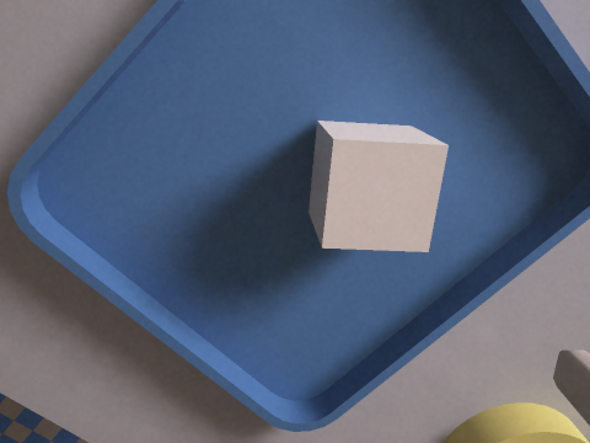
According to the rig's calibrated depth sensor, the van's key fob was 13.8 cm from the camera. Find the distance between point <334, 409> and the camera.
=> ~27.2 cm
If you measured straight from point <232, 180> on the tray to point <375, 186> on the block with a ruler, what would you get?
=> ~7.5 cm
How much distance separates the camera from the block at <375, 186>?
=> ~19.9 cm
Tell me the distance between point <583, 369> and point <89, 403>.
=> ~27 cm
